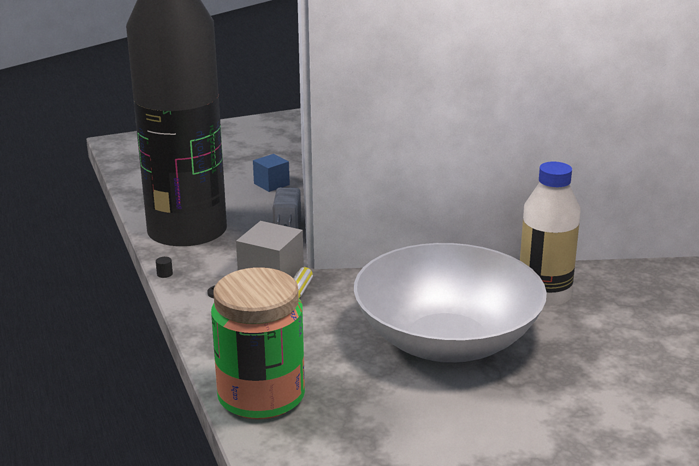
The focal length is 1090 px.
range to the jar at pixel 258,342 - 856 mm
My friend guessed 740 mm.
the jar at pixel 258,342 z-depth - 856 mm
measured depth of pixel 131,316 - 2241 mm
